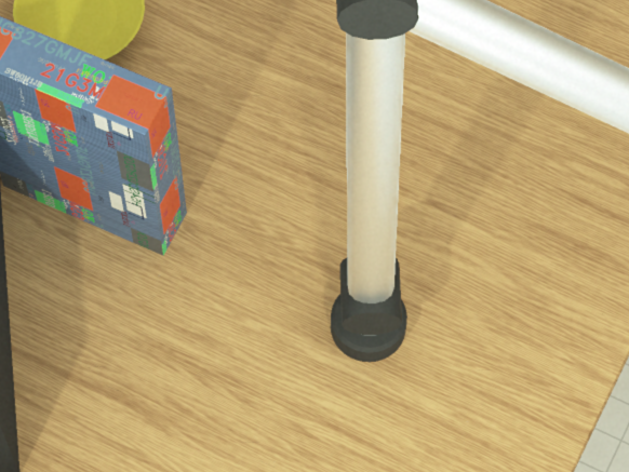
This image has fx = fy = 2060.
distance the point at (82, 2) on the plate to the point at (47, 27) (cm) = 5
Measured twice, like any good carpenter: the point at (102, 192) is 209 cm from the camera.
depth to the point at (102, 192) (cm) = 209
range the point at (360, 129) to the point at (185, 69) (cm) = 61
